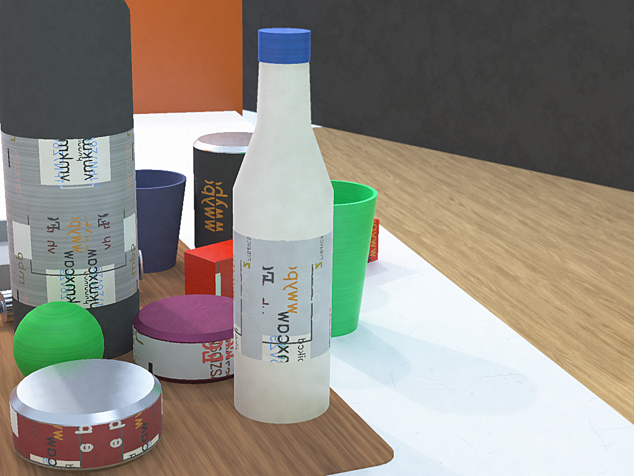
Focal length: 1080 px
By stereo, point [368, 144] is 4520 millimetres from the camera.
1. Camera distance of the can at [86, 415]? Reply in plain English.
That's 509 millimetres.
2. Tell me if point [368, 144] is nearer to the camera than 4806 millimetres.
Yes.
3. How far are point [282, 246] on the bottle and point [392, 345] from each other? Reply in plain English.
166 millimetres
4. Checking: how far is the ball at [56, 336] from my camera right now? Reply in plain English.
The camera is 581 millimetres from the ball at [56, 336].
